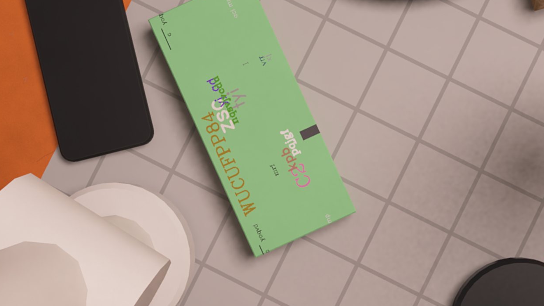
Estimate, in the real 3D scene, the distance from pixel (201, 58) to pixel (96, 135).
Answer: ~0.098 metres
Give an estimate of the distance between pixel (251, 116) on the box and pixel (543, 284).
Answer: ~0.242 metres
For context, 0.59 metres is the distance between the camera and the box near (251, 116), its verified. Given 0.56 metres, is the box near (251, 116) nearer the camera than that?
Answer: No
